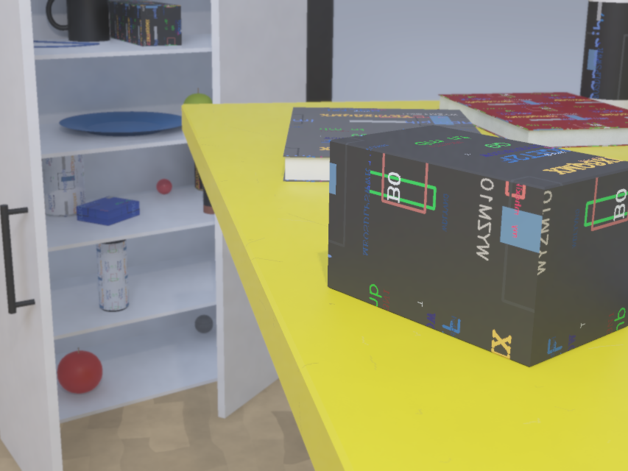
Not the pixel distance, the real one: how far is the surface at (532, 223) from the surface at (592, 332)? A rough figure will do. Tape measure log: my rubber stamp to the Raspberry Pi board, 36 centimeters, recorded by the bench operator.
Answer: About 7 centimeters.
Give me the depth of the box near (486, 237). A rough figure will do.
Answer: About 37 centimeters.
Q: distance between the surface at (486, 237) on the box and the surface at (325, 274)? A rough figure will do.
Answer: About 12 centimeters.
